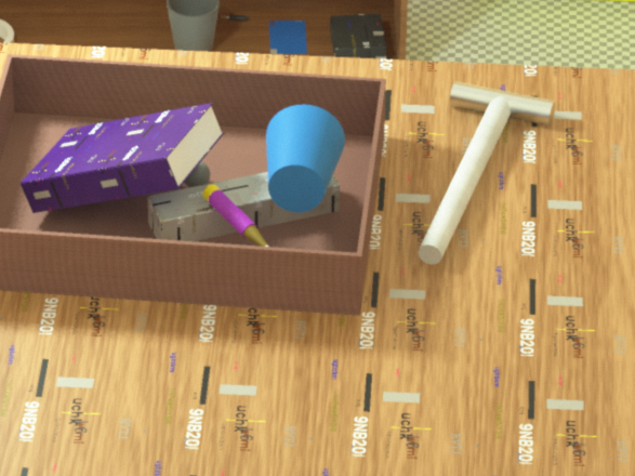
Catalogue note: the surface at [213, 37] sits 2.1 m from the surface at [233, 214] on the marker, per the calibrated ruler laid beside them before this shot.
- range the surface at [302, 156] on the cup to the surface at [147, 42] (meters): 2.2
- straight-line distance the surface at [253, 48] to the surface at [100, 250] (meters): 2.2
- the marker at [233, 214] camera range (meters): 4.5
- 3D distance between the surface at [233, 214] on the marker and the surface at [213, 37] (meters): 2.1
